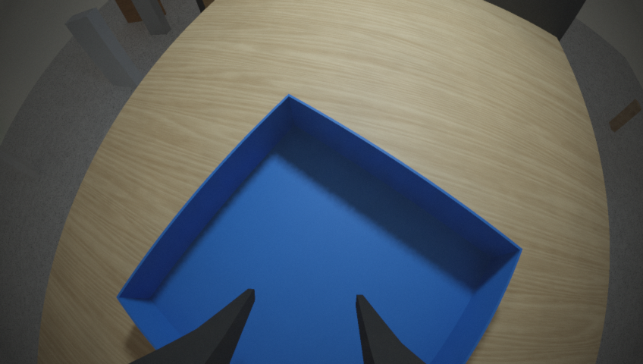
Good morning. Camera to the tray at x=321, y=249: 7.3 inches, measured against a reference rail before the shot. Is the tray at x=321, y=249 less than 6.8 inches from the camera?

nope

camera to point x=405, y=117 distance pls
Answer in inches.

9.1 inches

